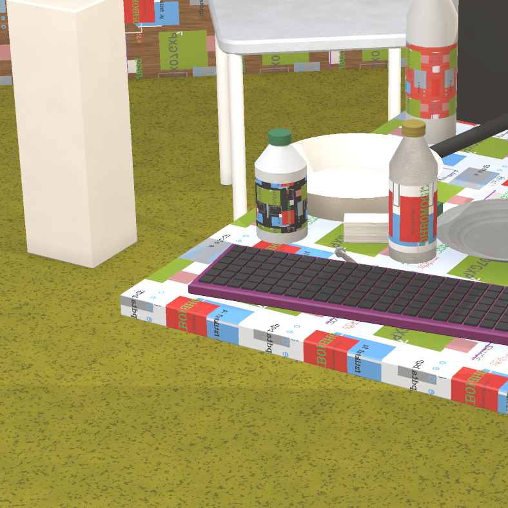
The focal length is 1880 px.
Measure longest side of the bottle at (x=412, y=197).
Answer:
Looks like 0.19 m.
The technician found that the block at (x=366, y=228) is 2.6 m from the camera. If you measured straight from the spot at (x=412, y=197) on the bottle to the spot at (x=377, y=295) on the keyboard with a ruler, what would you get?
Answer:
I get 0.16 m.
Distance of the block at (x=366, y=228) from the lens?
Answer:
Depth: 2.6 m.
